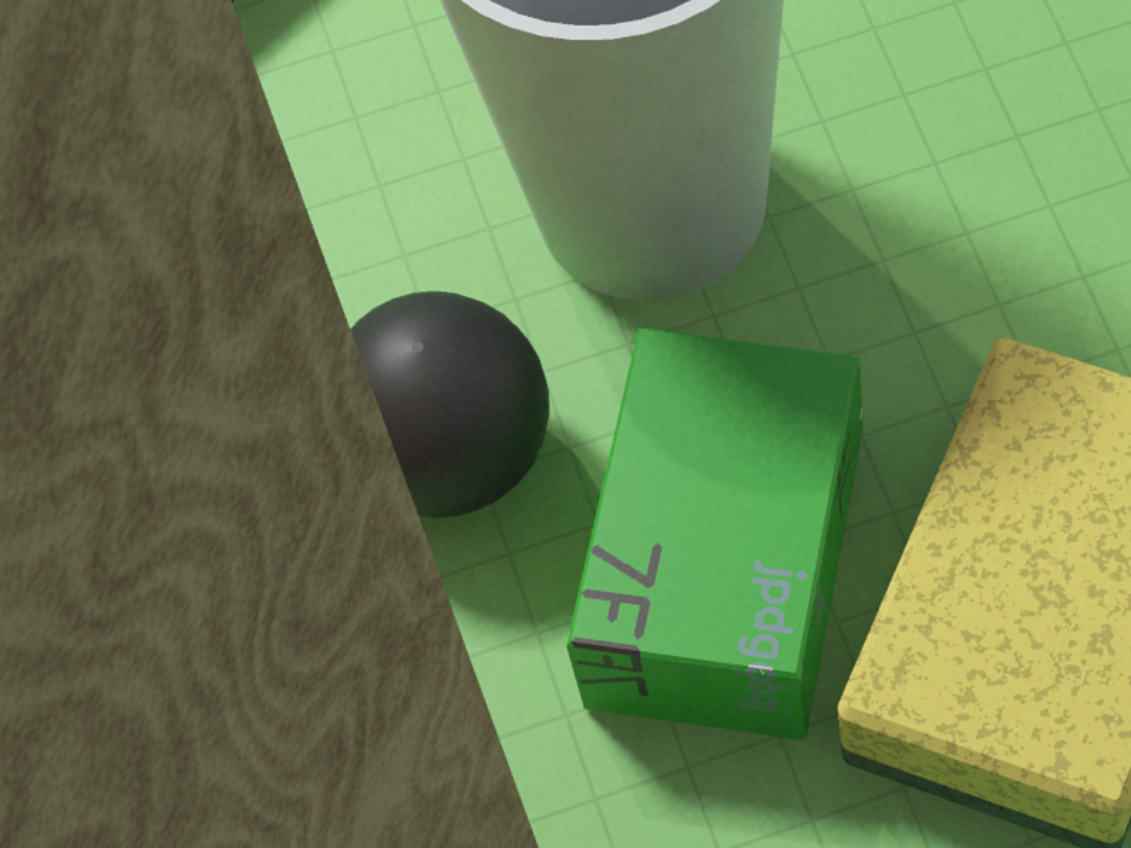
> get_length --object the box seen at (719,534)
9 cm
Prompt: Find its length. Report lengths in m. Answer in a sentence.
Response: It's 0.09 m long.

